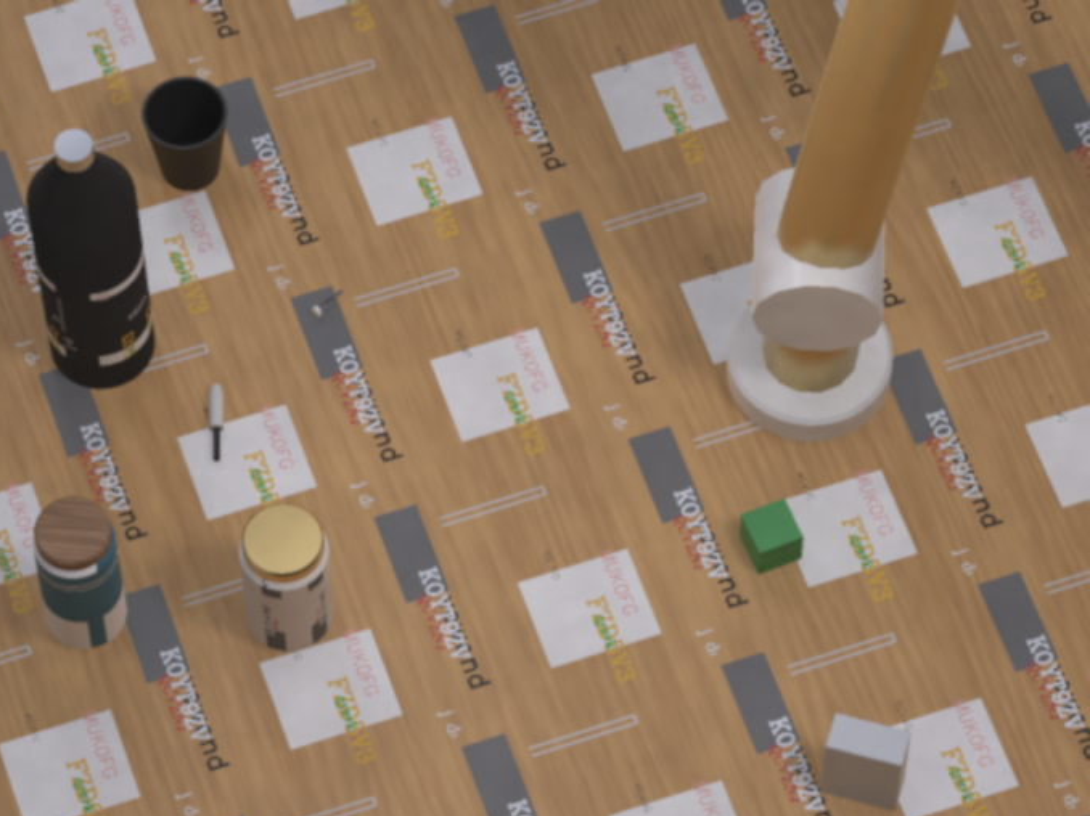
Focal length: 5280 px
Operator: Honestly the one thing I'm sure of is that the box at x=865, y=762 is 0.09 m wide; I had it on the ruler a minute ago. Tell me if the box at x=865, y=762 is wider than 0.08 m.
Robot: yes
